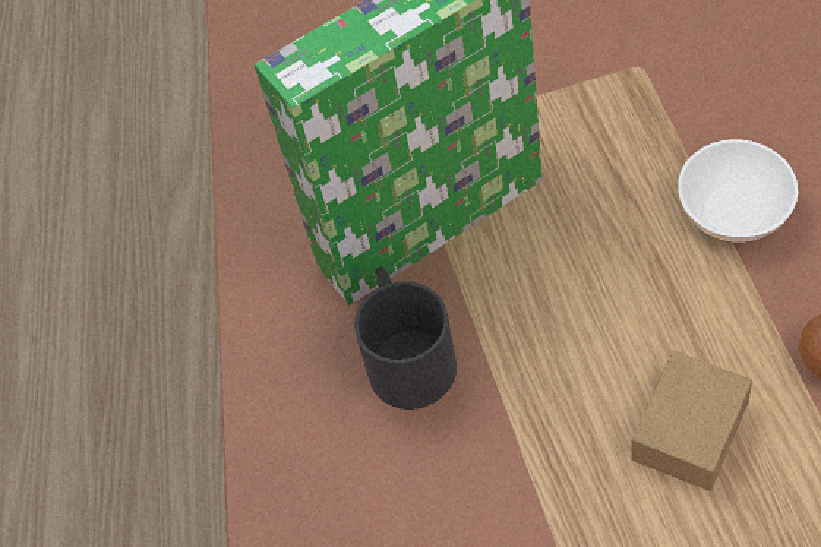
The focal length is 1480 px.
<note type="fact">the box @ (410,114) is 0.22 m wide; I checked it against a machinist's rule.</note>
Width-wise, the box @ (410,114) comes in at 0.22 m.
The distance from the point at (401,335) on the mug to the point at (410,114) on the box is 0.21 m.
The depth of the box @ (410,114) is 1.15 m.
